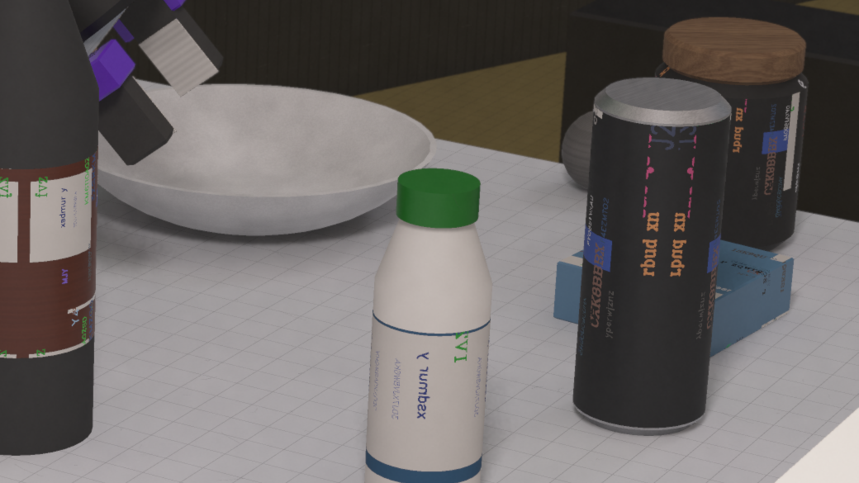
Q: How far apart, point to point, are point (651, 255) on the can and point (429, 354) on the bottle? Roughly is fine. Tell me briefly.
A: Roughly 13 centimetres.
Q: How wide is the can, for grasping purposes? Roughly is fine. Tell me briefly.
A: 5 centimetres wide.
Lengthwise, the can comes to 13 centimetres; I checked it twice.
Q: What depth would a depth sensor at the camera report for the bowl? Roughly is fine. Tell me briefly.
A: 149 centimetres from the camera.
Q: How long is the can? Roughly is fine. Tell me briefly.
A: 13 centimetres, going by the figure you gave.
